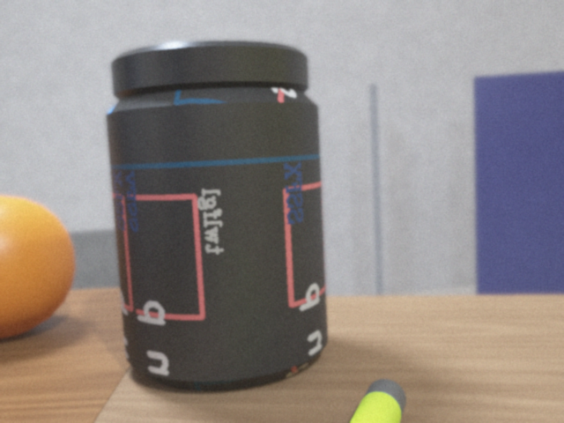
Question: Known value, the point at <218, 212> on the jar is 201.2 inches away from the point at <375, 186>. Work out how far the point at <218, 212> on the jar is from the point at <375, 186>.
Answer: 201.2 inches.

